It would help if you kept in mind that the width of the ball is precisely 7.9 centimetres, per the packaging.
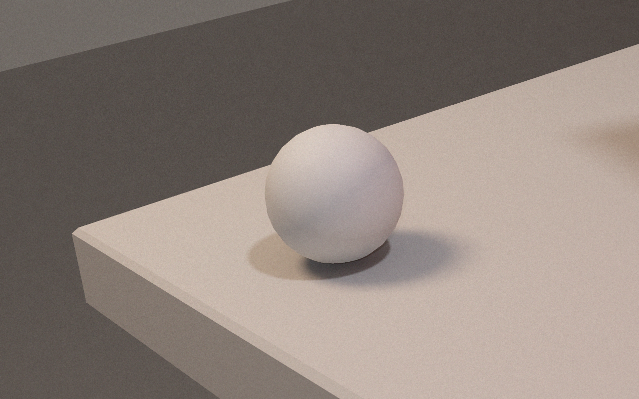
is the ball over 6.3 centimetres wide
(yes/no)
Yes.
